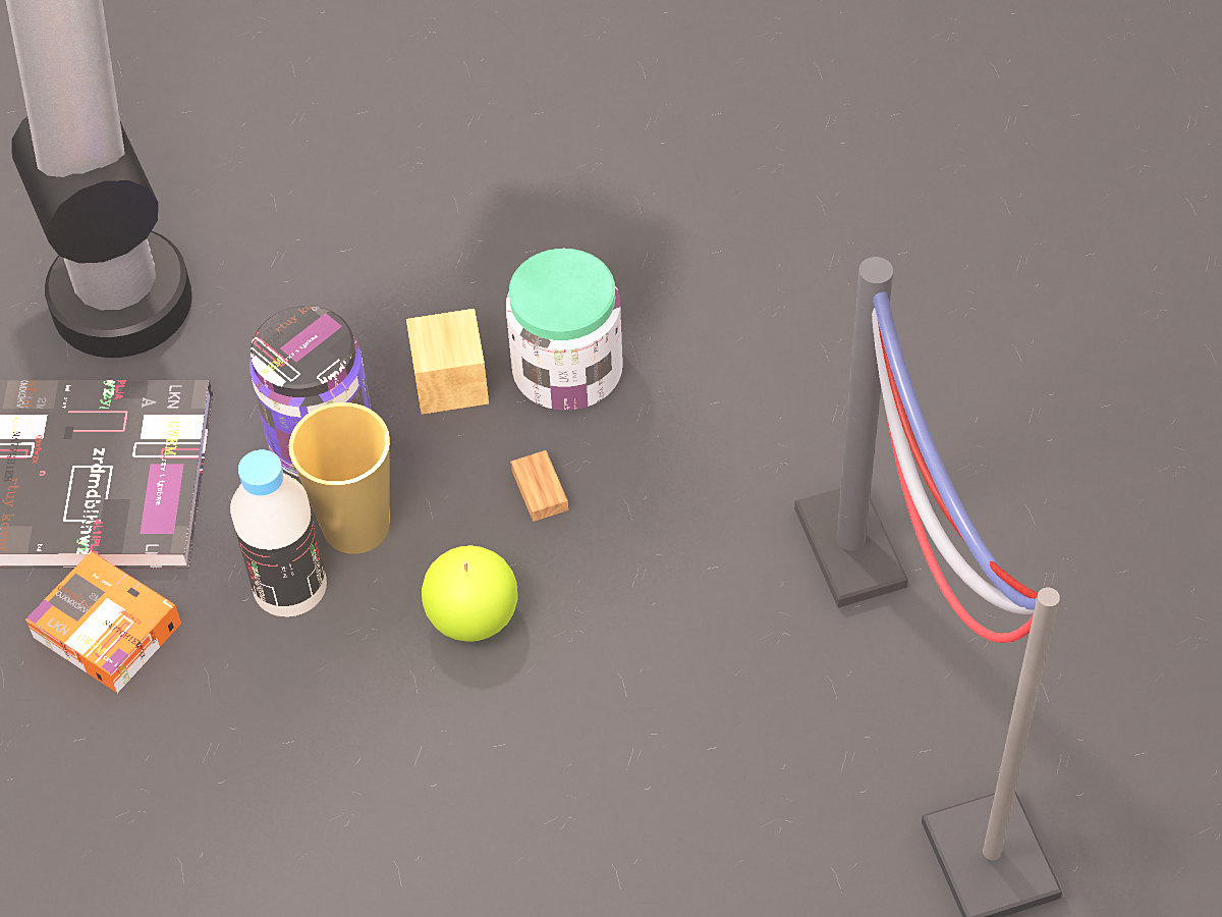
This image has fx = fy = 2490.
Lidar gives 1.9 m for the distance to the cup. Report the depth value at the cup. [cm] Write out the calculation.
Distance ≈ 190.0 cm (as stated)
No estimate is needed, so the answer is 190.0 cm.
